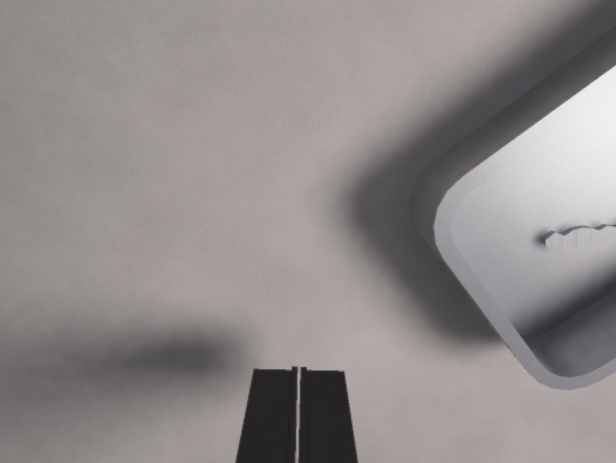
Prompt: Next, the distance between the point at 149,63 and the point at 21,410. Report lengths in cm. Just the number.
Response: 13

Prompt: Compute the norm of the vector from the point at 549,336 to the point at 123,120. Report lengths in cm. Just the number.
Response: 14.9

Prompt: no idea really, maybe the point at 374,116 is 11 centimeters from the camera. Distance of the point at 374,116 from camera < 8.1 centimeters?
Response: no

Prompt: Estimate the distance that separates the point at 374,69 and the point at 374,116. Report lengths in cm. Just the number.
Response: 1.3

